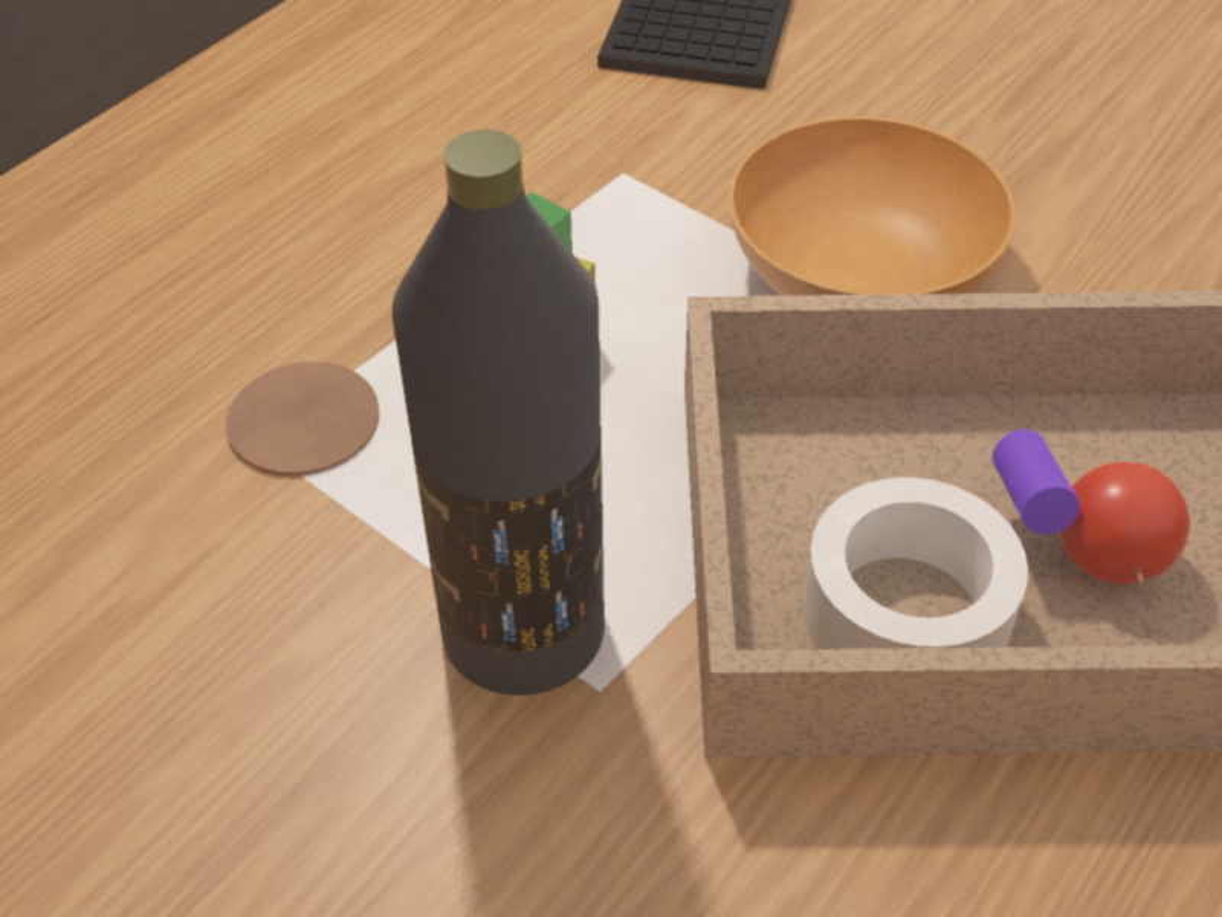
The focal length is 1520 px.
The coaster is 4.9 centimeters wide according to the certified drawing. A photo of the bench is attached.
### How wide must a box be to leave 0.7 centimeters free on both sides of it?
That comes to 6.3 centimeters.

